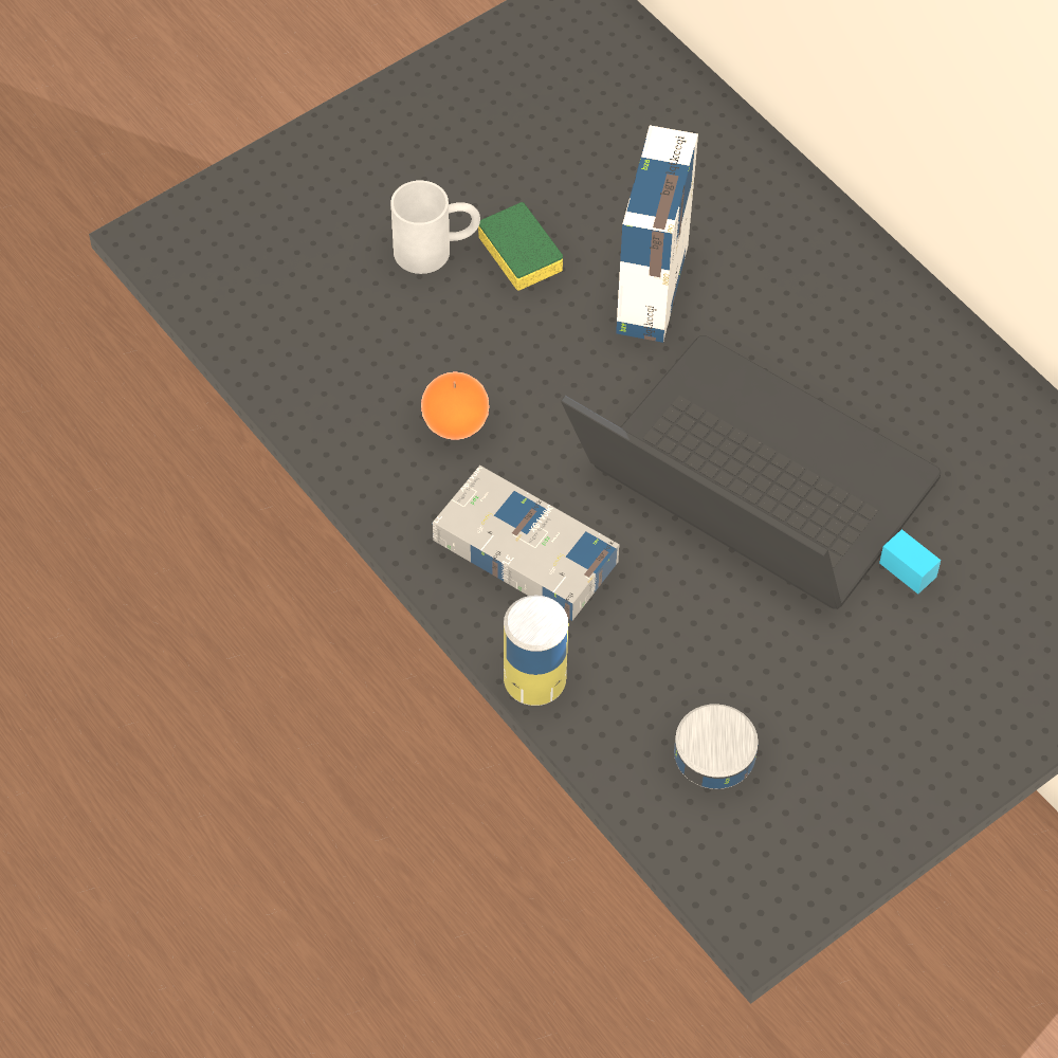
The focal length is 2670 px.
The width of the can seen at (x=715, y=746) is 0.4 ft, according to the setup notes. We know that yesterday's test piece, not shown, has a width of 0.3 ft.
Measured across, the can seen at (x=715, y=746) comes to 0.4 ft.
